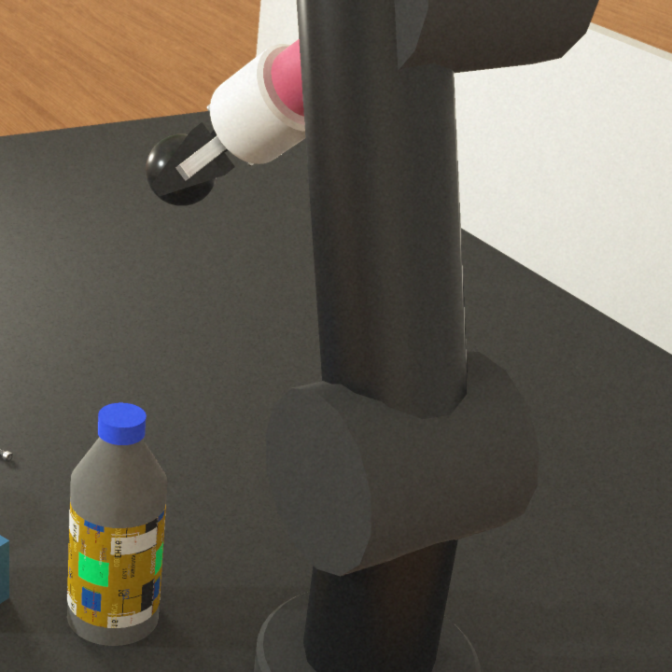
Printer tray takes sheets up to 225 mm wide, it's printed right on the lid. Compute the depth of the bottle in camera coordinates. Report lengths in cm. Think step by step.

Real size ≈ 6.1 cm
Endpoints: (69, 522), (164, 526)
Size in the image = sqrt((164 - 69)^2 + (526 - 522)^2) = 95 px
Focal length ≈ 1410 px
Distance = focal length * real size / size in the image = 1410 * 6.1 / 95 = 90.5 cm
